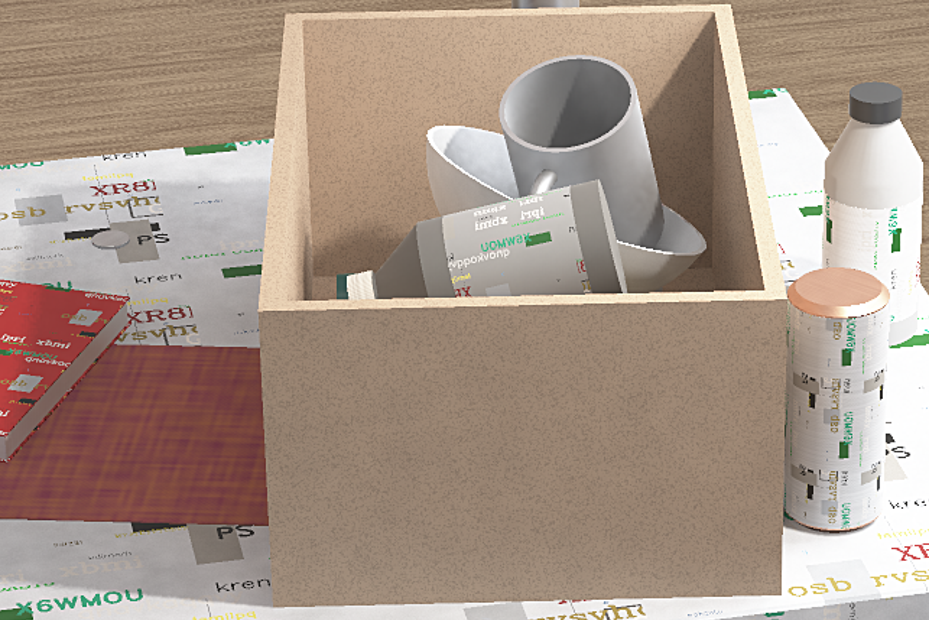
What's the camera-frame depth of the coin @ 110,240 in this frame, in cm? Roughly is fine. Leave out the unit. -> 226
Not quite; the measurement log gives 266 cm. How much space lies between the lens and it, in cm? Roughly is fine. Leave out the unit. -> 266
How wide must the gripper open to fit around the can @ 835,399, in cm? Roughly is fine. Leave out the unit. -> 6
